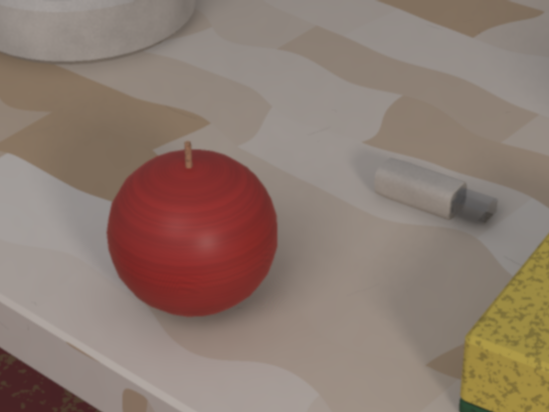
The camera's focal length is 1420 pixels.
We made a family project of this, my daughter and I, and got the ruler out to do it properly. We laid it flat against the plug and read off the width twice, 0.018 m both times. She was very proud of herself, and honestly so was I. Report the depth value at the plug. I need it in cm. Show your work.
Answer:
Real size = 1.8 cm (from the question)
Endpoints: (429, 212), (442, 173)
Size in the image = sqrt((442 - 429)**2 + (212 - 173)**2) = 41 px
Distance from the camera = focal length * real size / size in the image = 1420 * 1.8 / 41 = 62.3 cm
